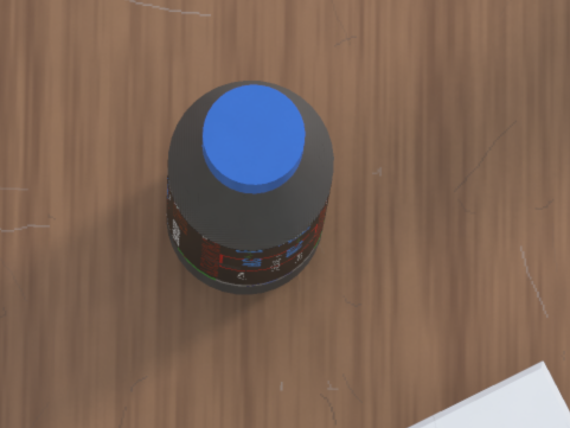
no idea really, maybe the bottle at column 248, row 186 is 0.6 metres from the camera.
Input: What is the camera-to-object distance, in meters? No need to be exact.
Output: It's 1.5 metres away.
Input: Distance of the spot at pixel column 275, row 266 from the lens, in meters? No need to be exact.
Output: It's about 1.6 metres away.
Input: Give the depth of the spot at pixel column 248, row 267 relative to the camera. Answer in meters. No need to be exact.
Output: 1.6 metres, roughly.
